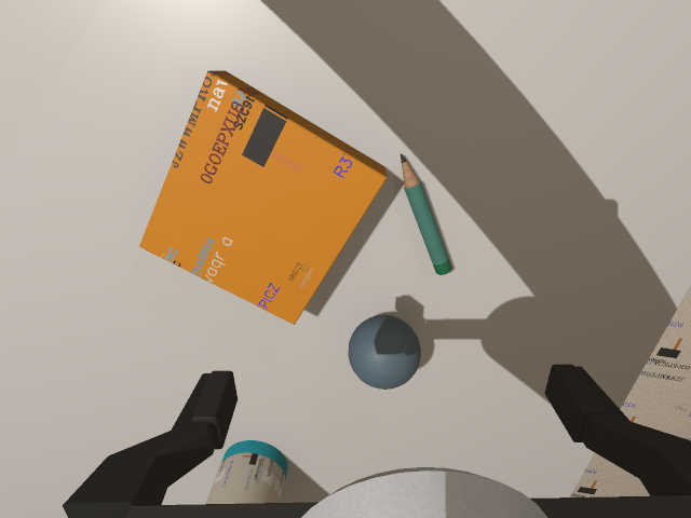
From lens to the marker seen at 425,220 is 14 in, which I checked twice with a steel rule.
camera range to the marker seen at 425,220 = 14 in
